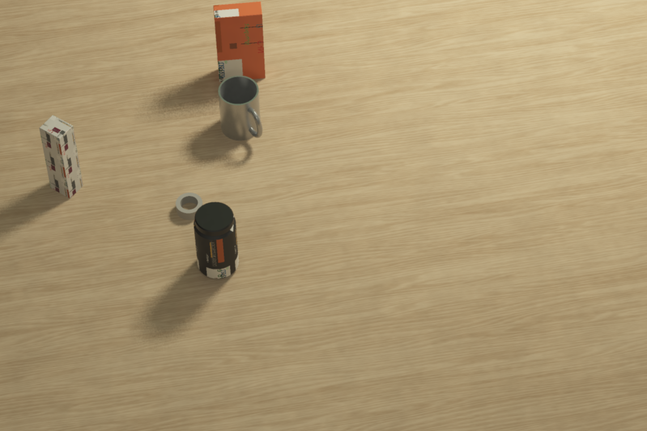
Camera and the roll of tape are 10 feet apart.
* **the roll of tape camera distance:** 10 feet
